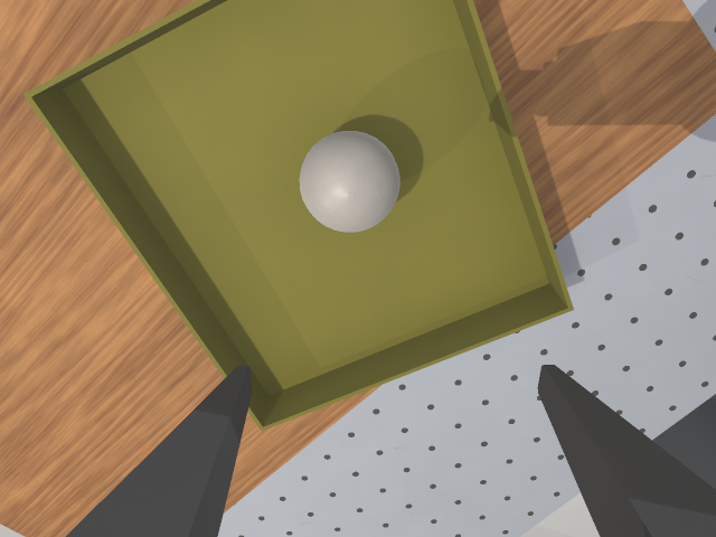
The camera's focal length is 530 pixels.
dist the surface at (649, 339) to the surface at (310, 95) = 0.298 meters
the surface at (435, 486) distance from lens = 0.45 meters
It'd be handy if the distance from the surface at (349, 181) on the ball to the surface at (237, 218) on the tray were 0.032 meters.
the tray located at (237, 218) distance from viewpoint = 0.34 meters
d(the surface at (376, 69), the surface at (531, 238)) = 0.148 meters
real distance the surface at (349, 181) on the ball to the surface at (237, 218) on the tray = 0.098 meters
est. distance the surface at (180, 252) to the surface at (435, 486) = 0.285 meters
